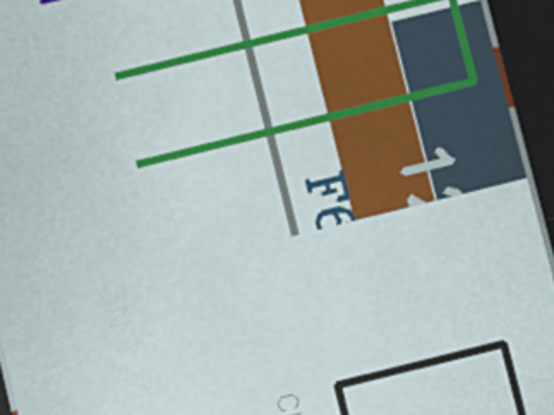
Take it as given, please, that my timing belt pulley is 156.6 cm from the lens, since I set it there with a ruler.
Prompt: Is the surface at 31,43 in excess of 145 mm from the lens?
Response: yes

